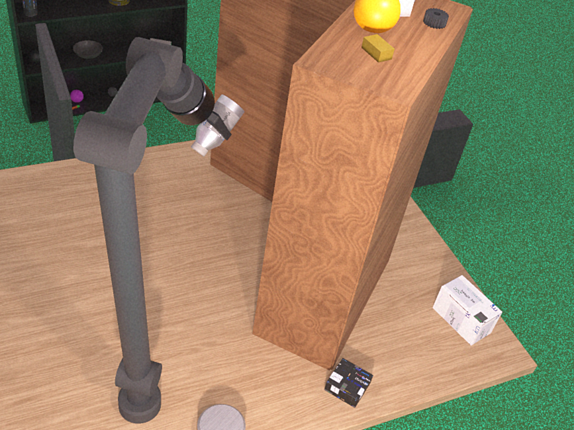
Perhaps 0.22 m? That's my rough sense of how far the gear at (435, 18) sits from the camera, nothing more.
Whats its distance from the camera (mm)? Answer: 1116 millimetres
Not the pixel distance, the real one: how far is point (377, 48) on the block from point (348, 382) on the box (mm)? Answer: 644 millimetres
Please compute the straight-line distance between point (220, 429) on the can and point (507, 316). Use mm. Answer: 1679 millimetres
